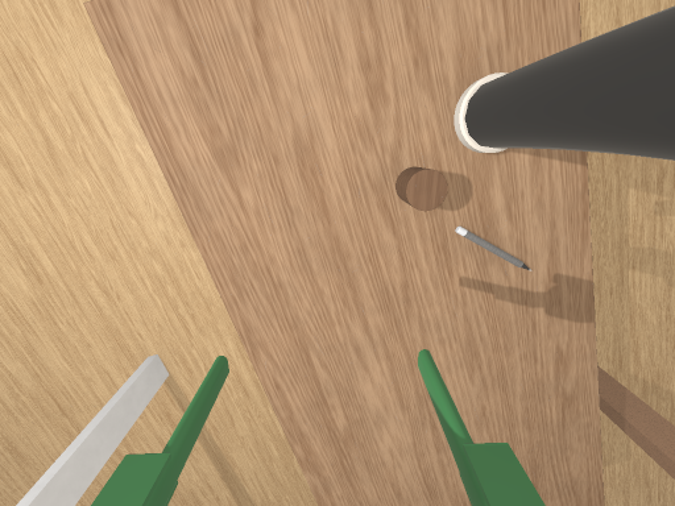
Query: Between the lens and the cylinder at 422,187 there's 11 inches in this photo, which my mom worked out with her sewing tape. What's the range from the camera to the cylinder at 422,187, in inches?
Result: 11 inches
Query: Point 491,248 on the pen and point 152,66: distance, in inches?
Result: 15.1 inches
